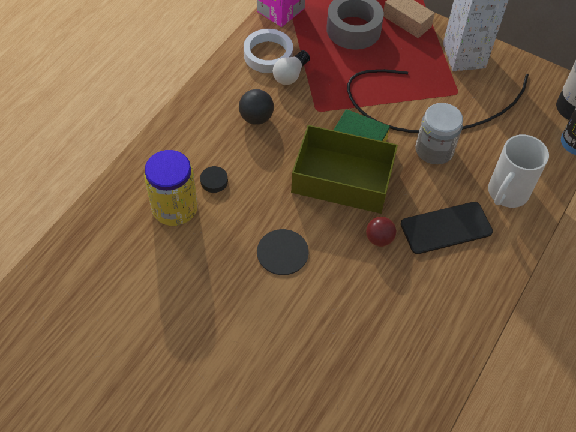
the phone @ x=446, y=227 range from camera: 1.39 m
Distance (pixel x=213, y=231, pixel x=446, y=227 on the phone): 0.41 m
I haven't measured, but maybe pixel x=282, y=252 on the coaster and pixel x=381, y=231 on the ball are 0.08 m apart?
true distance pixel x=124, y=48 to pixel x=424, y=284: 1.75 m
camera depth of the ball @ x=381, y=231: 1.34 m
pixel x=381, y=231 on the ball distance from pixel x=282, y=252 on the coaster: 0.17 m
